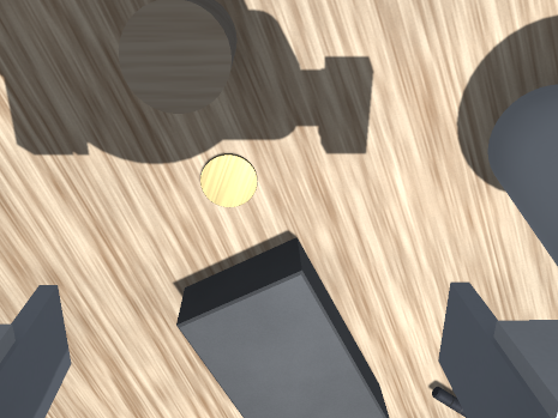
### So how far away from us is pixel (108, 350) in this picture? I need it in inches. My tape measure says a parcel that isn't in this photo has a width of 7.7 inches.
Approx. 10.1 inches

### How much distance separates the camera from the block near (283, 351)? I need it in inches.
Approx. 8.7 inches

